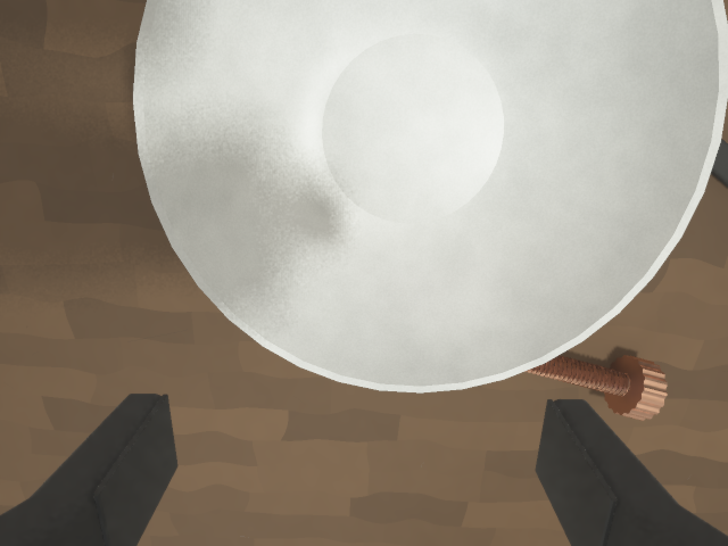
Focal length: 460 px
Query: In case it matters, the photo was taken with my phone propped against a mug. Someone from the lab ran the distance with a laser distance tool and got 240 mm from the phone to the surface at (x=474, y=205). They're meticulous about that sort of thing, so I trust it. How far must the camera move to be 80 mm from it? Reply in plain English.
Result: Going by the figure you gave, it's 160 mm.
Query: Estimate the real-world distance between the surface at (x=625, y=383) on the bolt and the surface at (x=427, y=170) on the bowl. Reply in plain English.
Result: I get 162 mm.
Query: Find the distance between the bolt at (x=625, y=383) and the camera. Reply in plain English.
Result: That's 258 mm.
